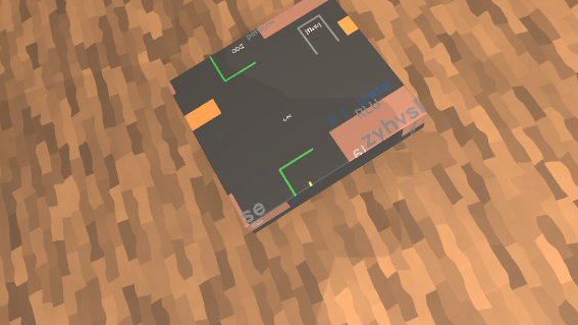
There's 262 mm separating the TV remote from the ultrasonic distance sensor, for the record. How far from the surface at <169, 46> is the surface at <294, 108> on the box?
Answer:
156 mm
